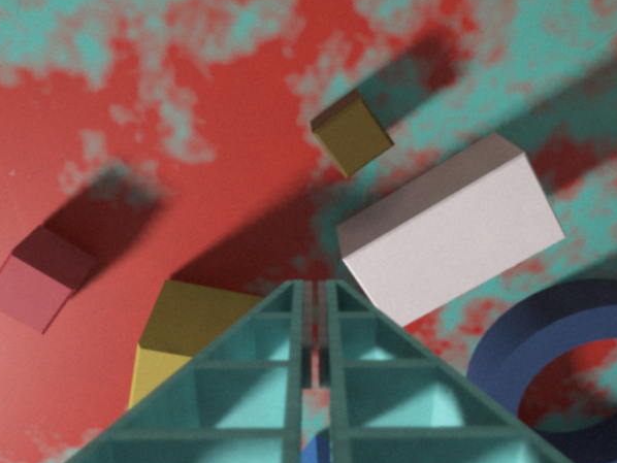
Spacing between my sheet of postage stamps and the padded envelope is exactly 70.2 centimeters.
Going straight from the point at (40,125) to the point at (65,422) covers 15.2 centimeters.
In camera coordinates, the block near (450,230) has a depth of 20.8 centimeters.
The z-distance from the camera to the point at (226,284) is 25.3 centimeters.
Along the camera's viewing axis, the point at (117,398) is 27.6 centimeters out.
